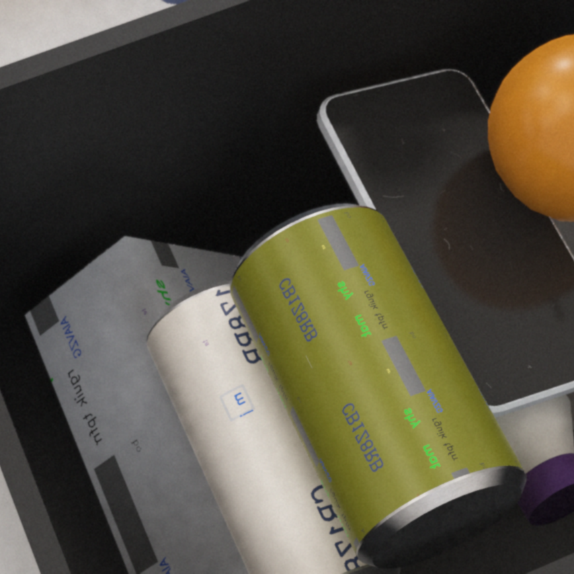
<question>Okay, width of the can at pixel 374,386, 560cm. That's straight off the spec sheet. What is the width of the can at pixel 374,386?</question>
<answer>That 560cm doesn't fit this picture. I'd estimate 6.5cm.</answer>
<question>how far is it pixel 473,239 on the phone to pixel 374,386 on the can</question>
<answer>11.4cm</answer>
